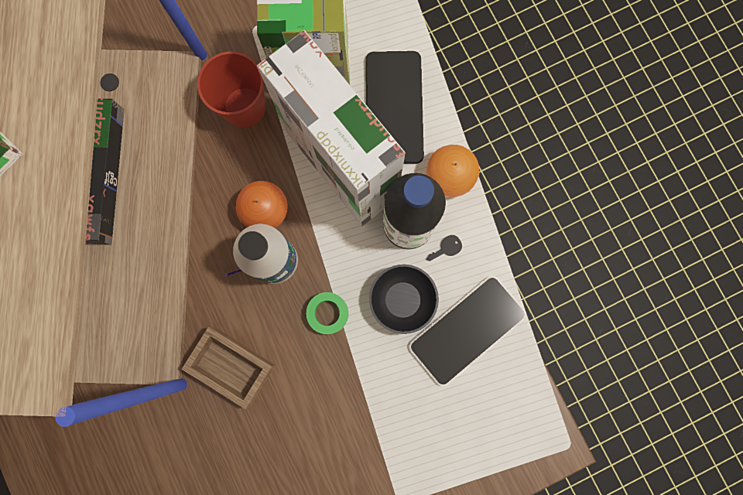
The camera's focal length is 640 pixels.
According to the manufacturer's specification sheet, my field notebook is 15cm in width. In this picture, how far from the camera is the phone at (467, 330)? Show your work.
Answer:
Real size ≈ 7.0 cm
Opposite edges: (449, 309), (485, 352)
Size in pixels = √((485 − 449)² + (352 − 309)²) = 56 px
Depth = focal length × real size ÷ size in pixels = 640 × 7.0 ÷ 56 = 80.0 cm
